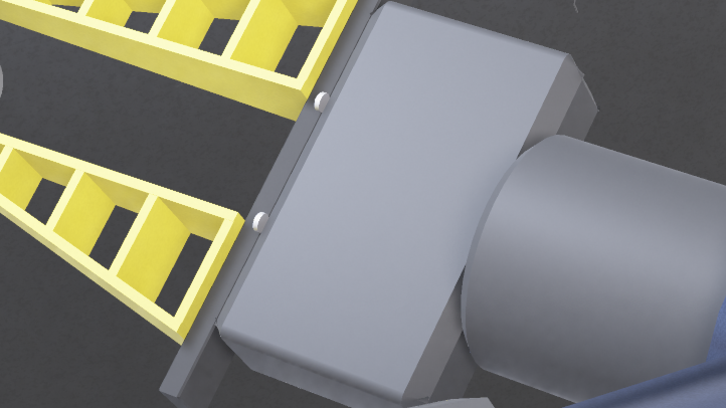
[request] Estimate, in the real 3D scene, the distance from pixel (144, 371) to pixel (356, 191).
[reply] 0.666 m
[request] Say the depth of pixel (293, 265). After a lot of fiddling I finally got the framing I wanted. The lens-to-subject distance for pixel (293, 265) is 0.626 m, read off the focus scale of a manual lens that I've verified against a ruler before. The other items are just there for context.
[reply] 0.626 m
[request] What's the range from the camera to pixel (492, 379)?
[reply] 1.371 m
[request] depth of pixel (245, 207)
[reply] 1.219 m
